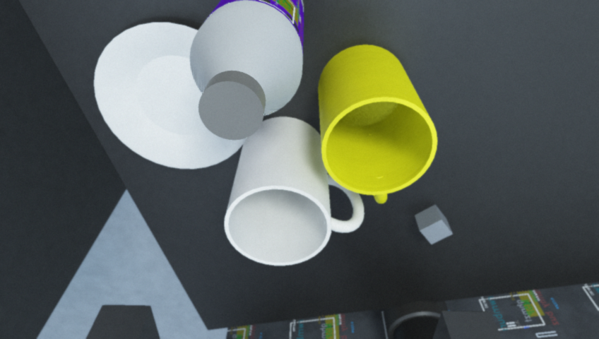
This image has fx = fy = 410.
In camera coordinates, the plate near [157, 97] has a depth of 39 cm.
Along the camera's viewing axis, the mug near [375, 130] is 39 cm out.
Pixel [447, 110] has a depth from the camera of 39 cm.
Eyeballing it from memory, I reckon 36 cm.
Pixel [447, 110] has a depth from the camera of 39 cm.
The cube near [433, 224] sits 44 cm from the camera.
